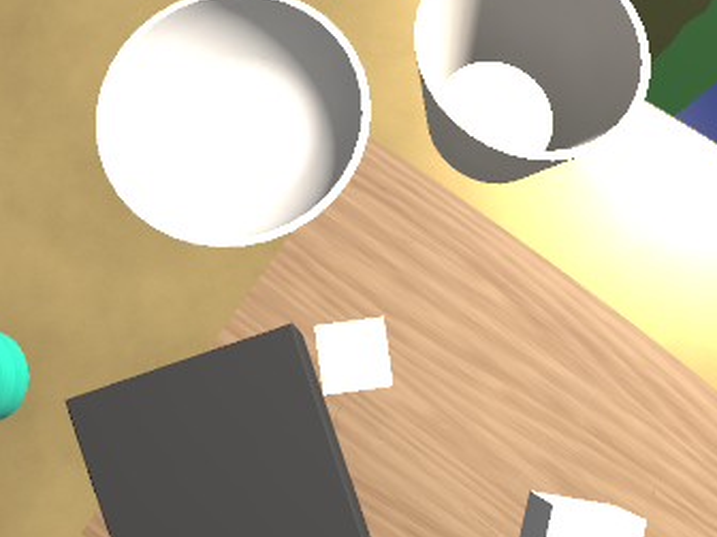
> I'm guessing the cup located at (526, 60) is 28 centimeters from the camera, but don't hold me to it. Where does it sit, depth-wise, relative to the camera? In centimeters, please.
31.9 centimeters
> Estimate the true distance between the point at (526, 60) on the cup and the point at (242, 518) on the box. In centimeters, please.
21.2 centimeters
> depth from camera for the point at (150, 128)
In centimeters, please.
31.4 centimeters
